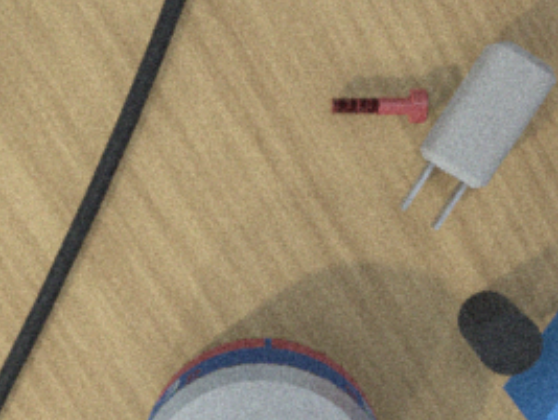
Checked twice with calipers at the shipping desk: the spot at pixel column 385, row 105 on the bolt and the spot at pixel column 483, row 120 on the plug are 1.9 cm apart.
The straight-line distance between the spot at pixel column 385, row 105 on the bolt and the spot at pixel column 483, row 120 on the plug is 1.9 cm.
